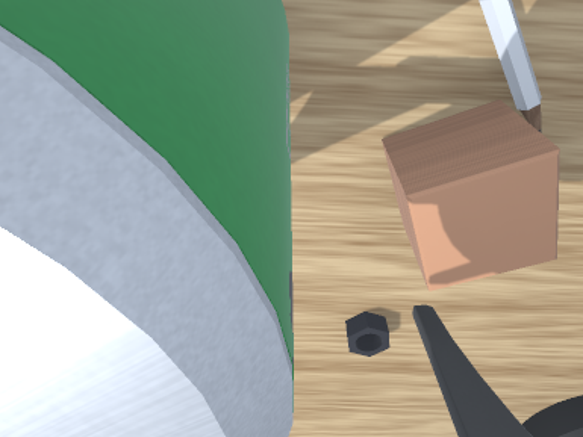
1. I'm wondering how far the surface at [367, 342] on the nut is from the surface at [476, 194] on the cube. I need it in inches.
4.4 inches
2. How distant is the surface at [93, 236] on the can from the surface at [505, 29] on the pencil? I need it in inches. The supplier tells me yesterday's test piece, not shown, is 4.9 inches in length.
5.3 inches
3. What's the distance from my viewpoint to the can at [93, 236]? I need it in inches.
0.7 inches
